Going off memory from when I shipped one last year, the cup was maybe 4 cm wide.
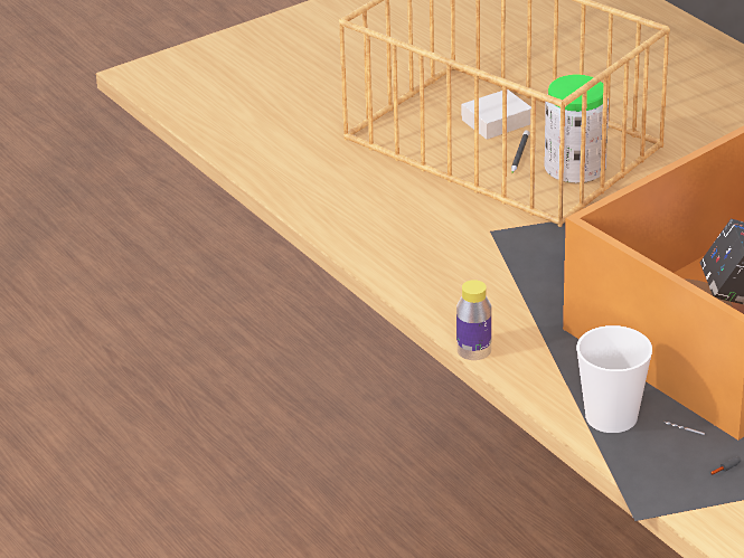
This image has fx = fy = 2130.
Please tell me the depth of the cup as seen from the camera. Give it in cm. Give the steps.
Real span ≈ 7.5 cm
Edges: (581, 379), (644, 379)
Span in the image = 644 − 581 = 63 px
Depth = focal length × real span / span in the image = 2130 × 7.5 / 63 = 253.6 cm
